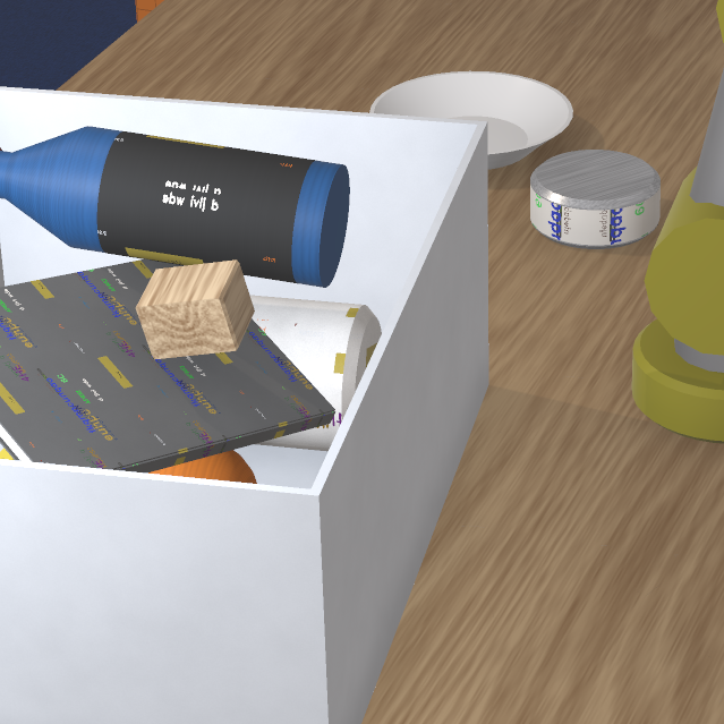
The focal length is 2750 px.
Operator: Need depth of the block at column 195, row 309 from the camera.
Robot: 4.6 feet
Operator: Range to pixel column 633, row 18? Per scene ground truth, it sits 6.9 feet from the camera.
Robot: 6.9 feet
